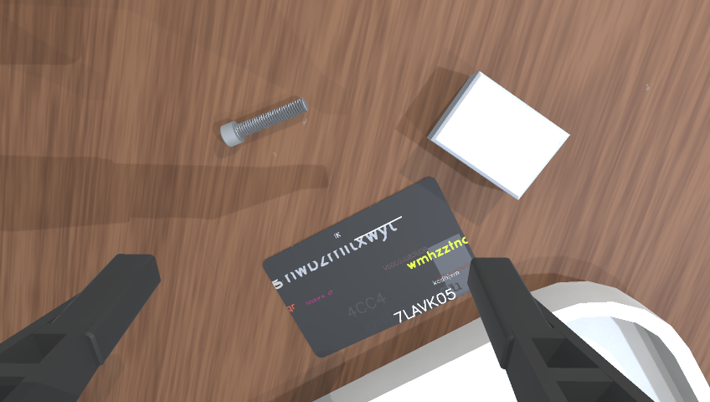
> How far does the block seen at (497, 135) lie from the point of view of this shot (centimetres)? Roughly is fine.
around 15 centimetres
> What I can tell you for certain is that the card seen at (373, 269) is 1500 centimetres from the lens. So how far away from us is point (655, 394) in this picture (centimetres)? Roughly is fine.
around 18 centimetres
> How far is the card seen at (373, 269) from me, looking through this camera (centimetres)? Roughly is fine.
That 1500 centimetres doesn't fit this picture. I'd estimate 18 centimetres.
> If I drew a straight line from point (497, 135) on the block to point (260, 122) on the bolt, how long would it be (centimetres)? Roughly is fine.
around 9 centimetres
